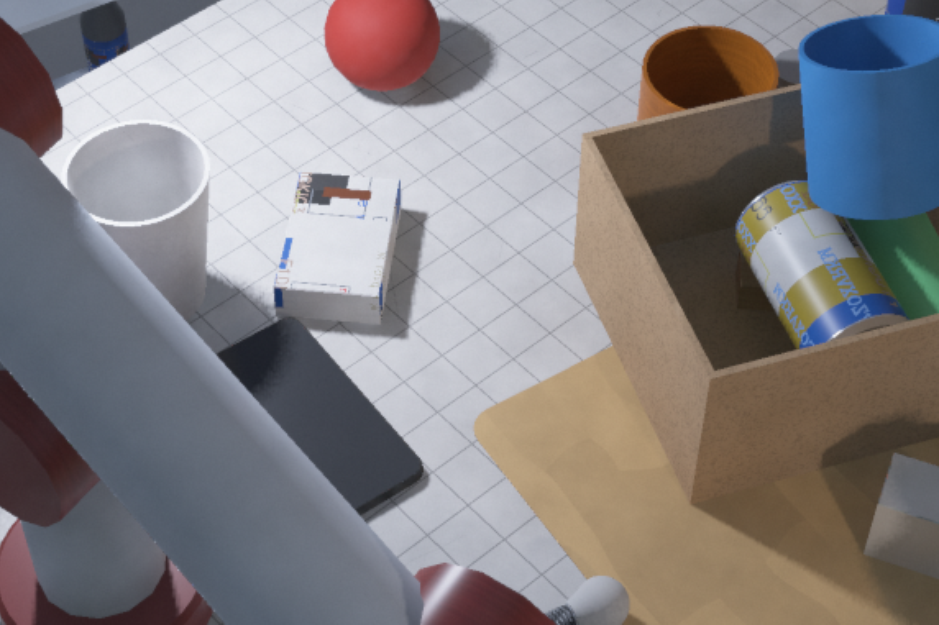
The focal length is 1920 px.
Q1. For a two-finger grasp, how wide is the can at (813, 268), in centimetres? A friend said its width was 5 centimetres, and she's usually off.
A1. 6.5 centimetres

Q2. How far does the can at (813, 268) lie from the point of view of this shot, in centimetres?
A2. 114.3 centimetres

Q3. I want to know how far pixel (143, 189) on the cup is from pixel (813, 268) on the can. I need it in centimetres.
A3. 42.4 centimetres

